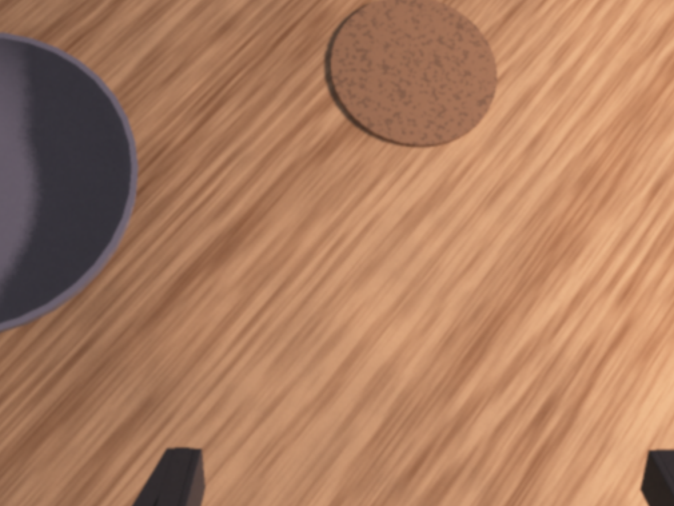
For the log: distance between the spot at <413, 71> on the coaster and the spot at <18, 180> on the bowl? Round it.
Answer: 23 cm
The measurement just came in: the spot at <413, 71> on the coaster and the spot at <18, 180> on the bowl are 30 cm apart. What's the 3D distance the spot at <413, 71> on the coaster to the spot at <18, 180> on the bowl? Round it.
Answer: 30 cm
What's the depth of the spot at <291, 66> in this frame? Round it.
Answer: 59 cm
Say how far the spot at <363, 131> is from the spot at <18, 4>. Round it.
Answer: 28 cm
